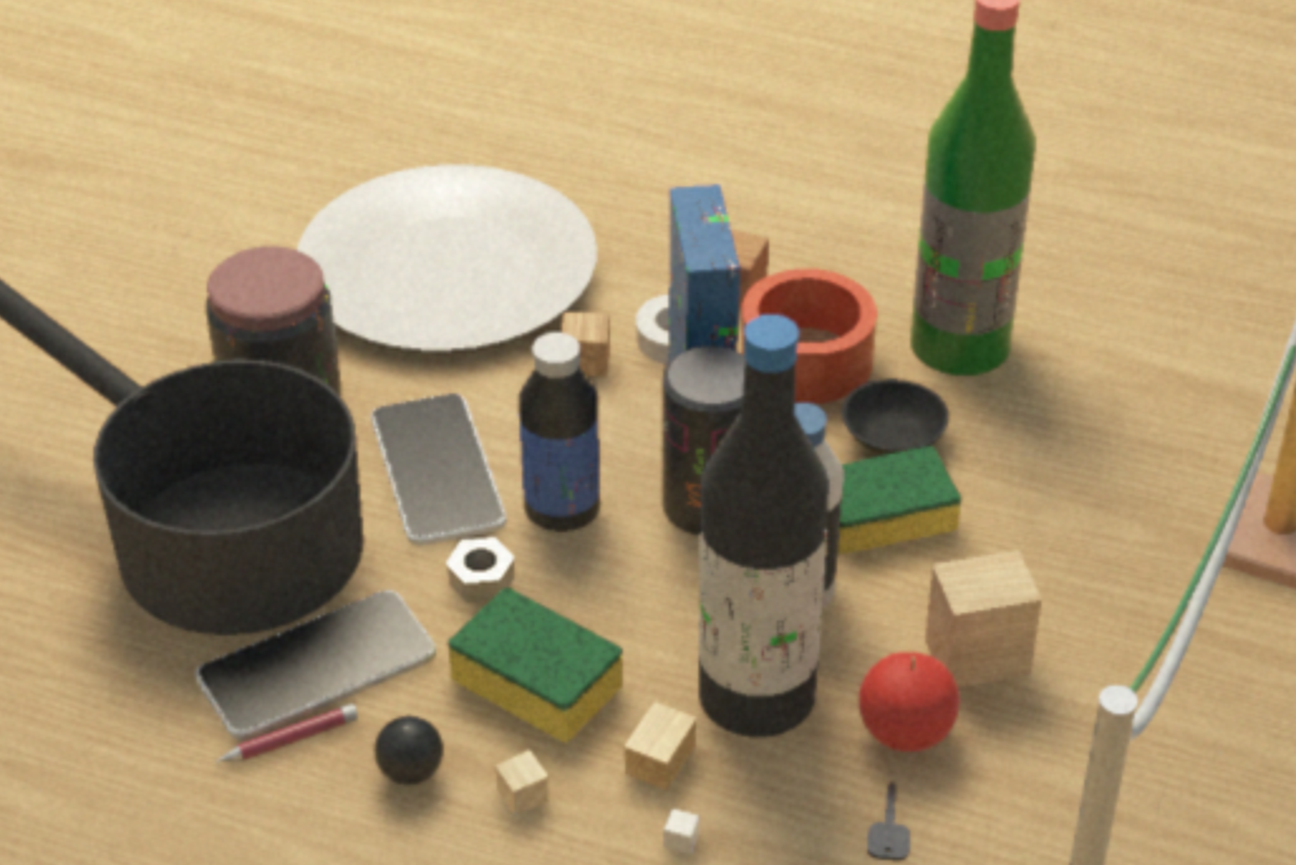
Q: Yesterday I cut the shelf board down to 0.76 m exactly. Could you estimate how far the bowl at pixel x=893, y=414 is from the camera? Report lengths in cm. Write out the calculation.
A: Real size ~ 7.1 cm
Edge pixels: (847, 425), (943, 404)
Apparent size = sqrt((943 - 847)**2 + (425 - 404)**2) = 98 px
Focal length ~ 2440 px
Depth = focal length * real size / apparent size = 2440 * 7.1 / 98 = 176.8 cm
